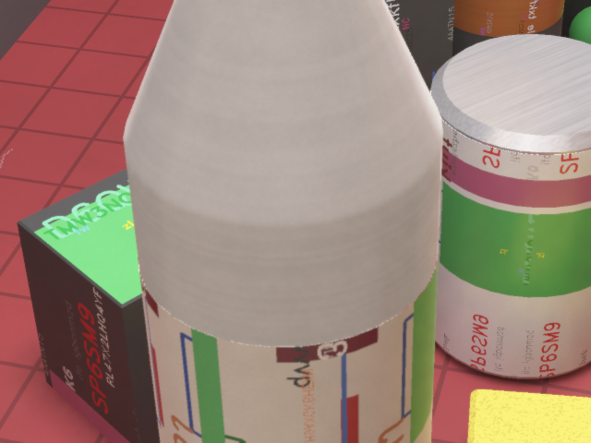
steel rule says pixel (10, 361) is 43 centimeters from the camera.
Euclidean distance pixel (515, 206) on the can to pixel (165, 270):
14.2 centimeters
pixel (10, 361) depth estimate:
43 centimeters
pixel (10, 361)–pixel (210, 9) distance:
21.9 centimeters
